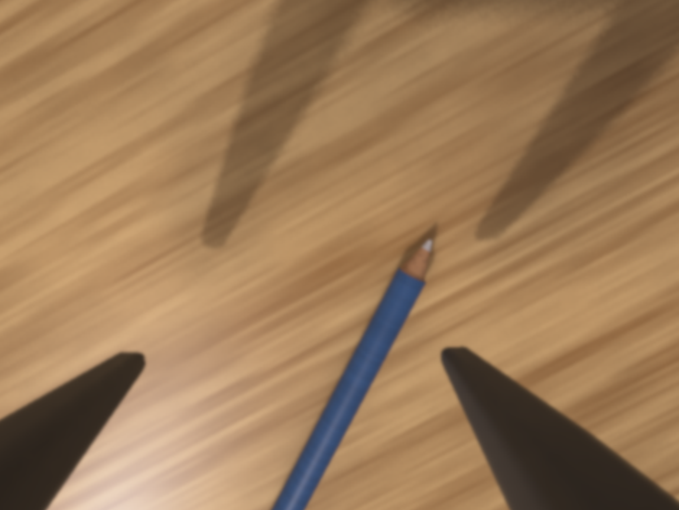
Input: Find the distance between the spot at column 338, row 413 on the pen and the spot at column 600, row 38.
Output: 143 millimeters.
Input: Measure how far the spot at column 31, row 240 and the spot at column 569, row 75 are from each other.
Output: 180 millimeters.
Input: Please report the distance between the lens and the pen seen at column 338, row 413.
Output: 160 millimeters.
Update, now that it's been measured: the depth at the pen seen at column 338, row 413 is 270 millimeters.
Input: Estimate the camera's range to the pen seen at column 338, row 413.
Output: 270 millimeters.
